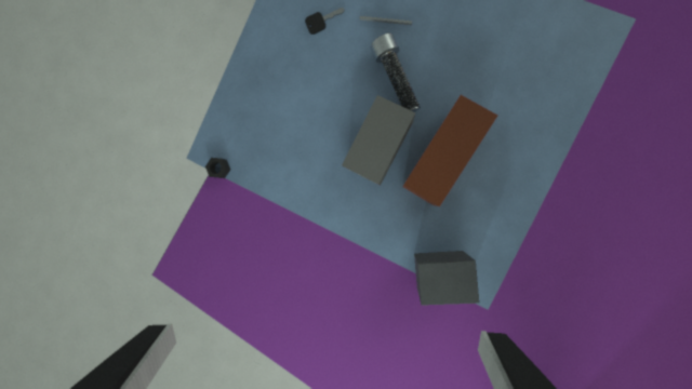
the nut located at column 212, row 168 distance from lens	44cm.
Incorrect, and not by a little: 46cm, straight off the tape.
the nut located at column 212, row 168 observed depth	46cm.
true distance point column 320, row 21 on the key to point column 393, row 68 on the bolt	12cm.
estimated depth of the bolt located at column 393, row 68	41cm.
